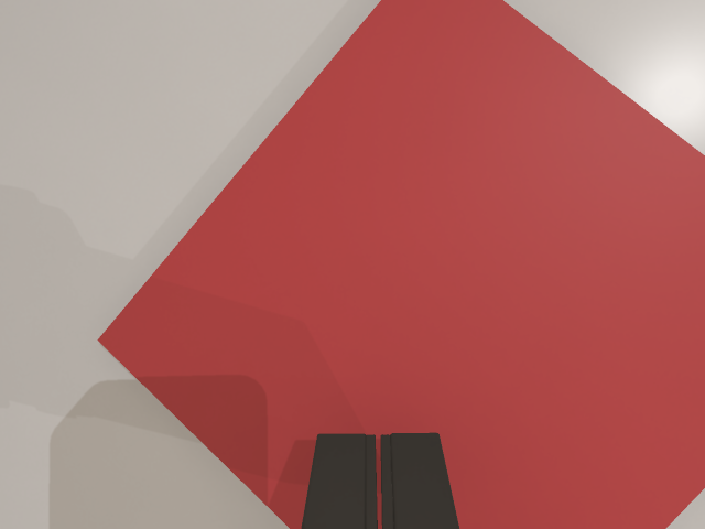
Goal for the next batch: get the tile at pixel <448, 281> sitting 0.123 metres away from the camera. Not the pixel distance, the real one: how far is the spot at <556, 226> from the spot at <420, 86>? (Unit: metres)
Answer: 0.037
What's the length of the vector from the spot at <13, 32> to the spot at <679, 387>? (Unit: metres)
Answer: 0.154
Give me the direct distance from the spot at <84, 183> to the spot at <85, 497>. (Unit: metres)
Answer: 0.067
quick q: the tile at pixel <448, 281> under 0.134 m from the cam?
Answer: yes
